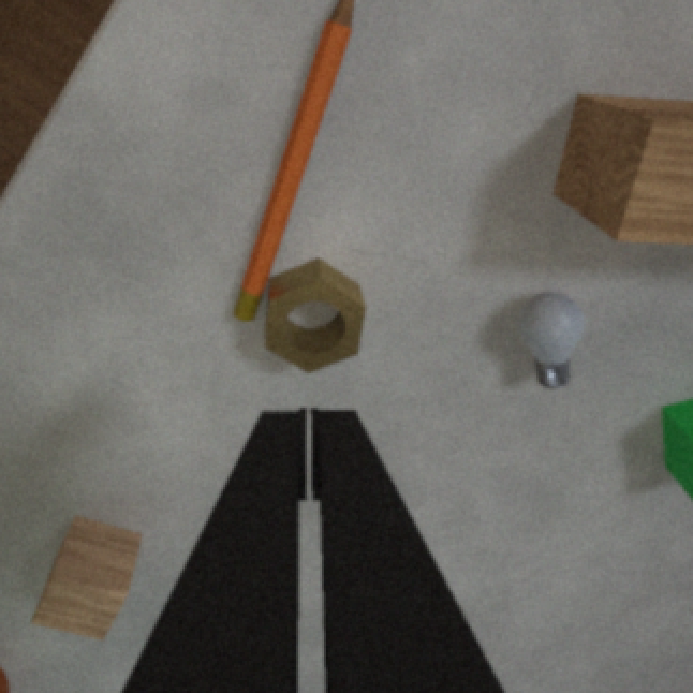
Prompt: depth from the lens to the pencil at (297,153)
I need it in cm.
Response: about 17.2 centimeters

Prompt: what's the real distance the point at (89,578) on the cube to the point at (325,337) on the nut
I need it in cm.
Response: about 13.3 centimeters

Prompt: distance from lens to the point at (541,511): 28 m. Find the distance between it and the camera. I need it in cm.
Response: It looks closer to 28.3 centimeters, so I'd double-check that 28 m.

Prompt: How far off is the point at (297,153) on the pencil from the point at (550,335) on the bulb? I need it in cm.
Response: about 10.5 centimeters

